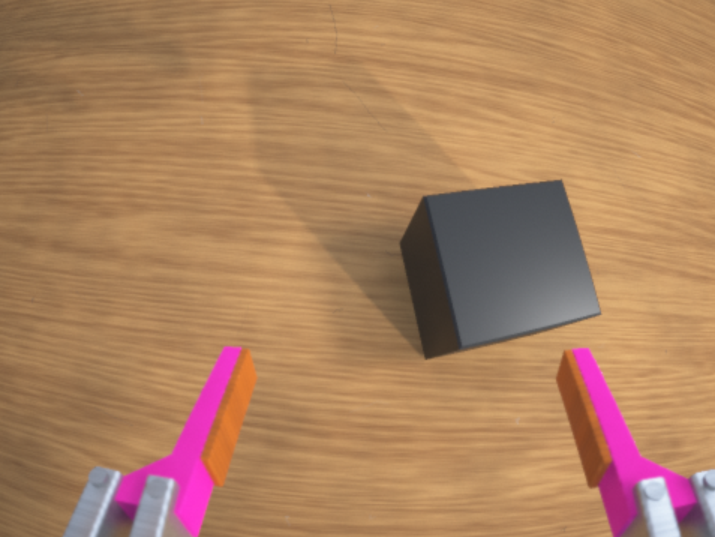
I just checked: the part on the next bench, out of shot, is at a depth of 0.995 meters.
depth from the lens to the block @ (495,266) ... 0.17 meters
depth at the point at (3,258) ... 0.219 meters
